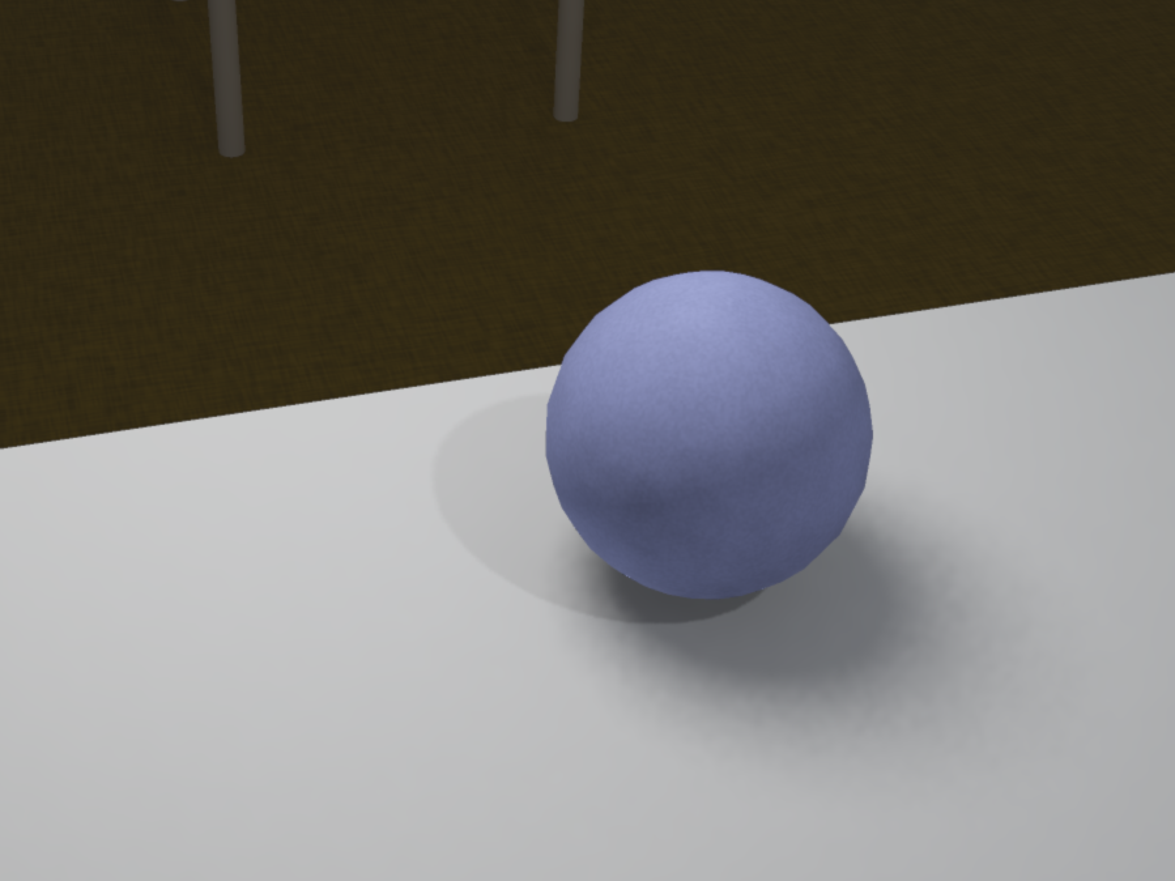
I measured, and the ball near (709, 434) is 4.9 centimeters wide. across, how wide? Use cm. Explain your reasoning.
Actual size ≈ 4.9 cm (given)
Answer: 4.9 cm
